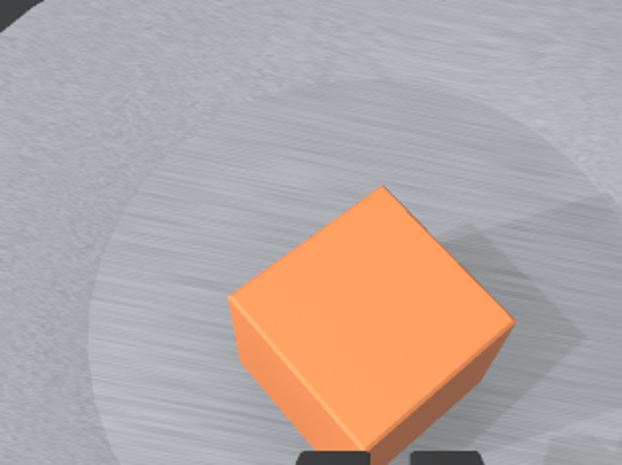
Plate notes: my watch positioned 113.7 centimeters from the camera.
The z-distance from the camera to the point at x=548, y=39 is 24.6 centimeters.
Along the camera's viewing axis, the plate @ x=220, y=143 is 23.6 centimeters out.
